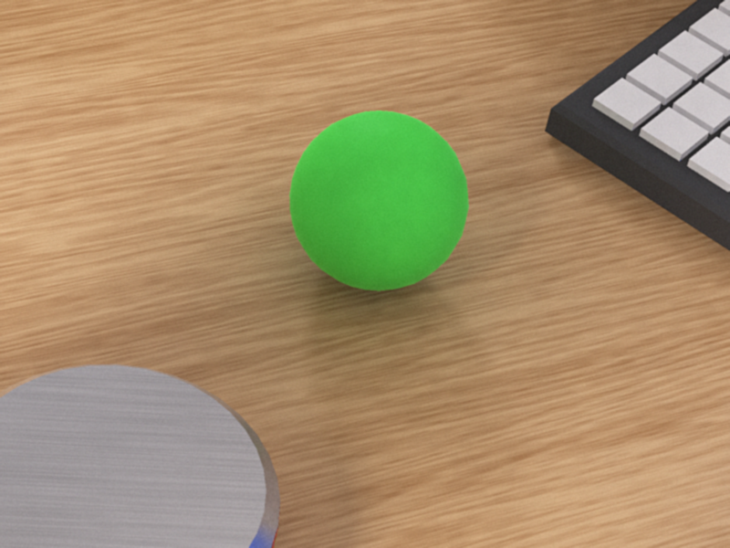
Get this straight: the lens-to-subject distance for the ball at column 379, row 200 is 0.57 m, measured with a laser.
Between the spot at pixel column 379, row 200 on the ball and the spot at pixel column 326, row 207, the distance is 0.016 m.
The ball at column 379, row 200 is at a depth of 0.57 m.
